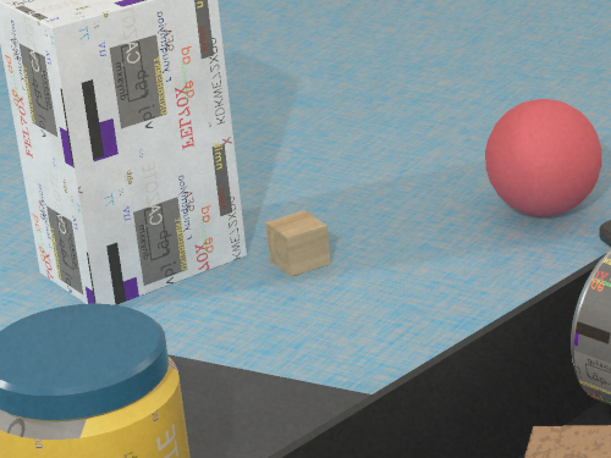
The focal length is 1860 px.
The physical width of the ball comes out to 0.065 m.
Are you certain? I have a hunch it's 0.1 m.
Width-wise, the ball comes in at 0.065 m.
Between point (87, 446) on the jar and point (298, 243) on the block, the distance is 0.299 m.
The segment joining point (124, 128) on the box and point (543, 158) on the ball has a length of 0.228 m.
